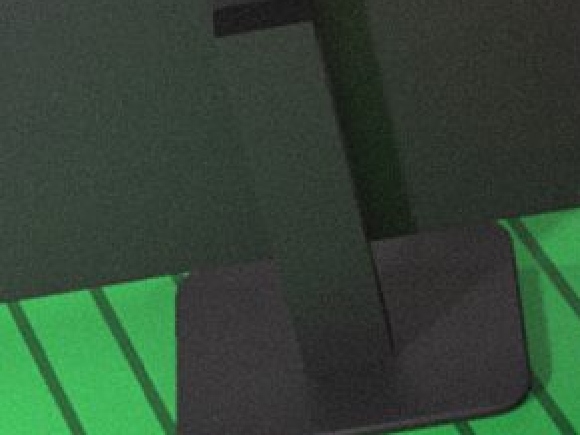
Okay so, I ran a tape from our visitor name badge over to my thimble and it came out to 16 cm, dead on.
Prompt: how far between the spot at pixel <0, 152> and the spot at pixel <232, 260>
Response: about 16 cm

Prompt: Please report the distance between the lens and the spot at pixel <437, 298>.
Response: about 175 cm

